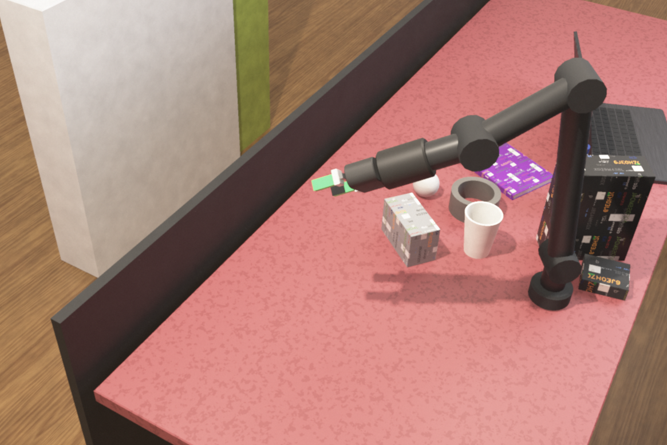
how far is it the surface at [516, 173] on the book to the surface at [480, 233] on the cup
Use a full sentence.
The distance from the surface at [516, 173] on the book to the surface at [480, 233] on the cup is 0.31 m.
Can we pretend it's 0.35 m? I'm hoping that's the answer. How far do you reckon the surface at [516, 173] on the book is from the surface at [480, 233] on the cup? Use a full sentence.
In the real scene, the surface at [516, 173] on the book and the surface at [480, 233] on the cup are separated by 0.31 m, point to point.
